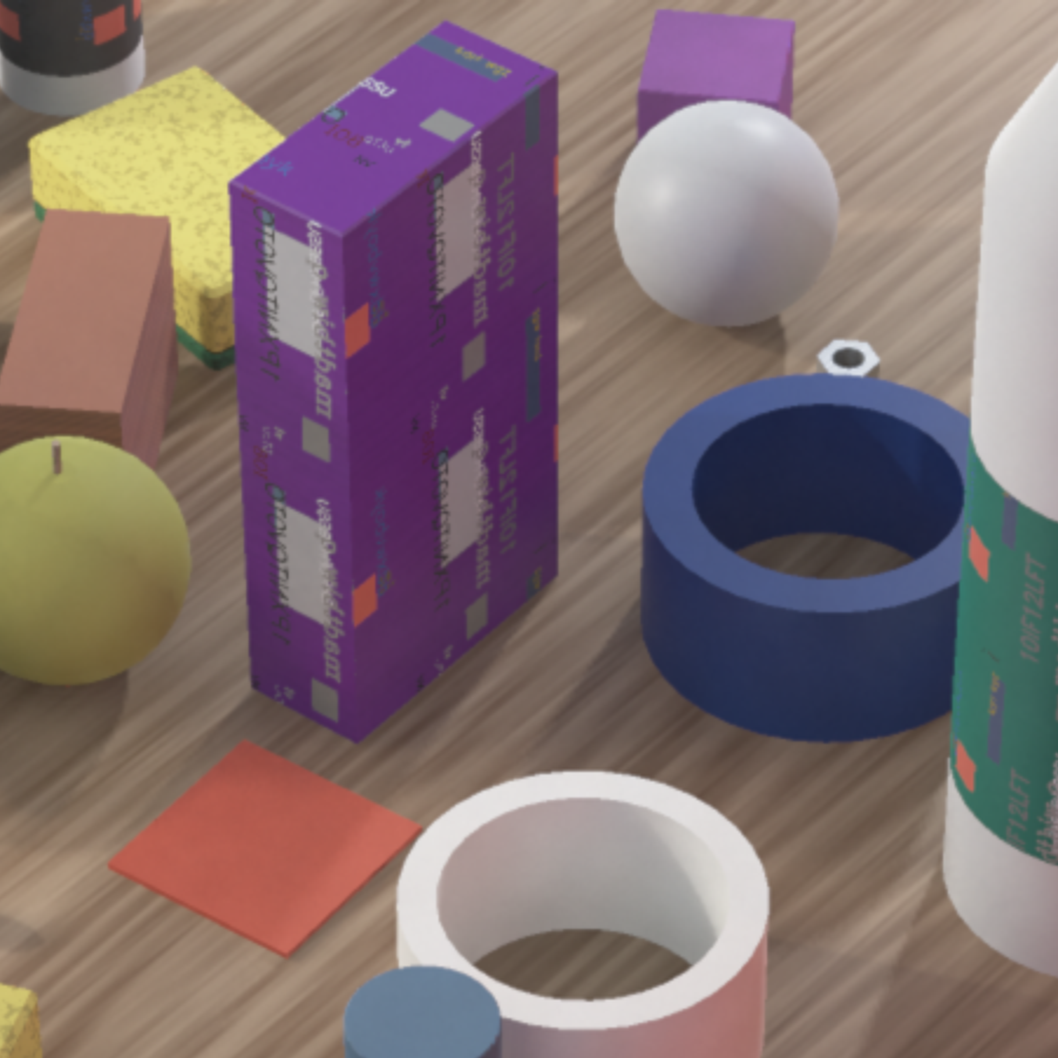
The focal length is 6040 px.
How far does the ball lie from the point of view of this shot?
5.8 feet
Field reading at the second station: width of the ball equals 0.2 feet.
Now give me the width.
0.2 feet
